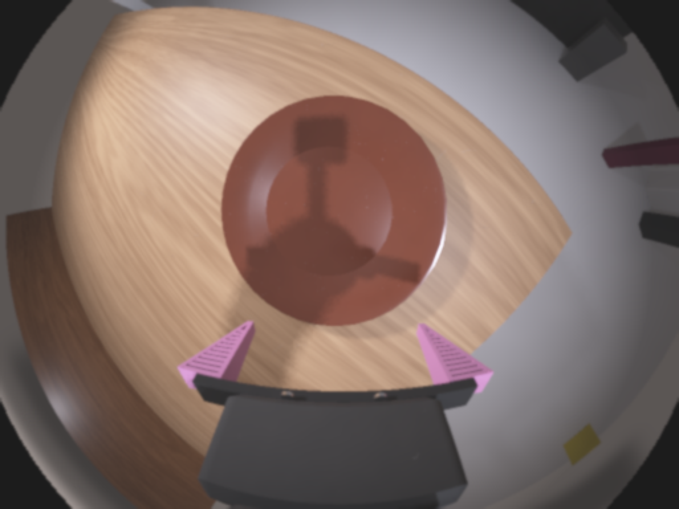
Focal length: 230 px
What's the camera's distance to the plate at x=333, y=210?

I'd say 213 mm.

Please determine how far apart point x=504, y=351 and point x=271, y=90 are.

The distance is about 1490 mm.

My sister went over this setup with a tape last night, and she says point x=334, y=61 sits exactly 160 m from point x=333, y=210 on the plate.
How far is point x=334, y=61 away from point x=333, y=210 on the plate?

I think there's been a mix-up: it looks like 164 mm, not 160 m.

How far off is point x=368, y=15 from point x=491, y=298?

Estimated: 1462 mm.

